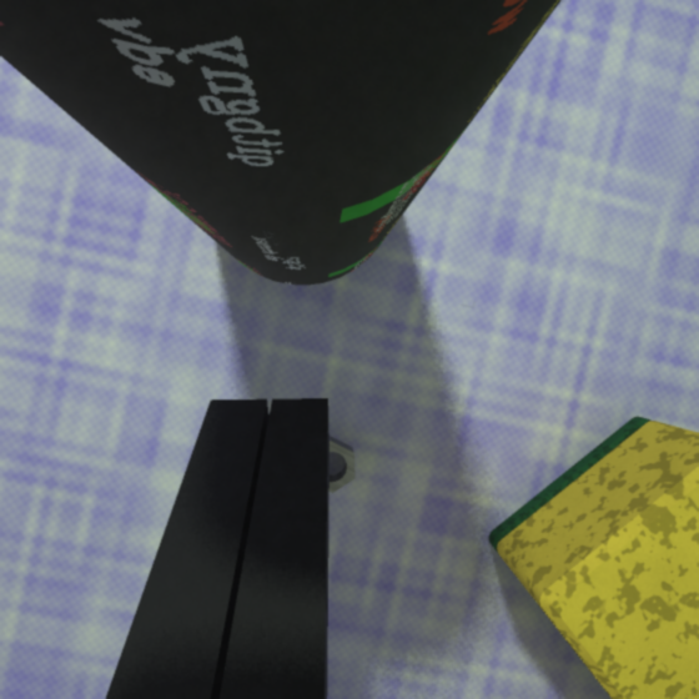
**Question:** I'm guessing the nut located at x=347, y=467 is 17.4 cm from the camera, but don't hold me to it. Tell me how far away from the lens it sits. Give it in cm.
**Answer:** 13.9 centimeters.

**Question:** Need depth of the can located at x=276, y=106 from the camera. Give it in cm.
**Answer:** 2.7 centimeters.

